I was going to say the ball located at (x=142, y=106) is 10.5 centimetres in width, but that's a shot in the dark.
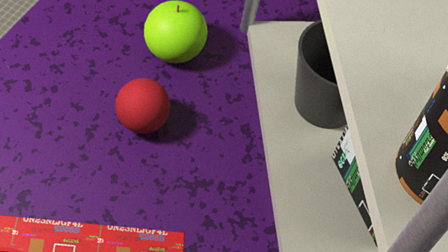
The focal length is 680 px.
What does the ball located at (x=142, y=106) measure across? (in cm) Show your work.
Depth ~ 64.7 cm
Edges: (115, 105), (170, 105)
Size in the image = 170 - 115 = 55 px
Physical size = depth * size in the image / focal length = 64.7 * 55 / 680 = 5.2 cm
